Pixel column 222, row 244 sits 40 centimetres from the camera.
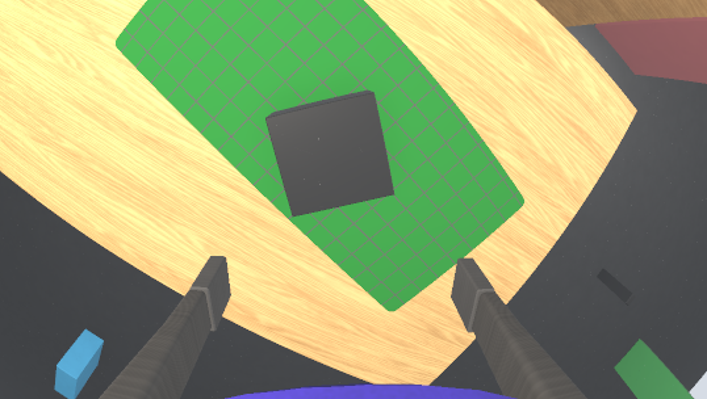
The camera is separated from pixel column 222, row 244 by 40 centimetres.
